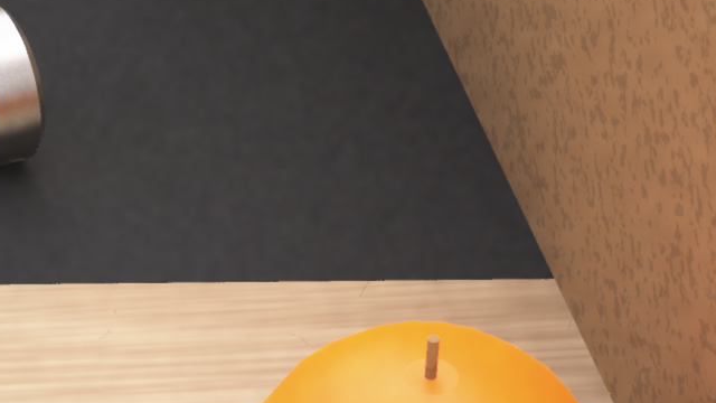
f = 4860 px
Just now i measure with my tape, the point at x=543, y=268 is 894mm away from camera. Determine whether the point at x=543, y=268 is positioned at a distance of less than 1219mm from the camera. yep
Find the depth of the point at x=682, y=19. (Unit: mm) The depth is 797mm.
